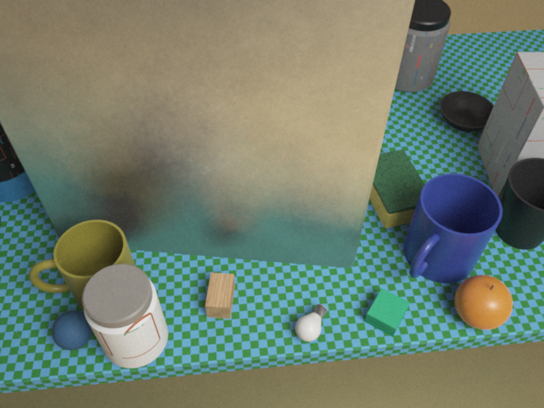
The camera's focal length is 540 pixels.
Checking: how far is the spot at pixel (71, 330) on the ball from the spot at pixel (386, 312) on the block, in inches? 13.7
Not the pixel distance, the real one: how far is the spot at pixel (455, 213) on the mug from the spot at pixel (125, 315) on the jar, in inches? 16.7
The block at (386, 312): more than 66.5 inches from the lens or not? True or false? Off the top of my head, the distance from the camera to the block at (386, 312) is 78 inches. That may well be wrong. False.
